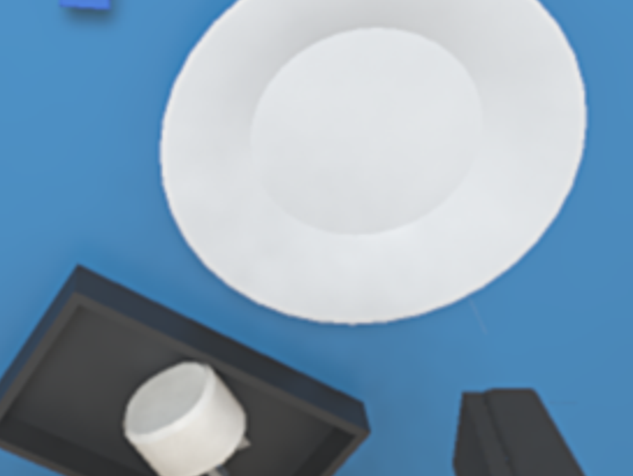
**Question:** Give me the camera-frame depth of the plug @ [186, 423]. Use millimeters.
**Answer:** Approx. 447 millimetres

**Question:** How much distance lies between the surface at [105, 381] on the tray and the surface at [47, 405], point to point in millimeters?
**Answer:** Approx. 29 millimetres

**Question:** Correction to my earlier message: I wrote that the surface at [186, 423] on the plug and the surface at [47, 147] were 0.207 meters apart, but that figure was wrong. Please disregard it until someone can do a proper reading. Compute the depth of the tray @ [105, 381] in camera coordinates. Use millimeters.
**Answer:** Approx. 481 millimetres

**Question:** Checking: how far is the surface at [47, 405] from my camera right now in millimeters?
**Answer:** Approx. 484 millimetres

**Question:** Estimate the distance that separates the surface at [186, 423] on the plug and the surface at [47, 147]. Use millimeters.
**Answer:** Approx. 126 millimetres

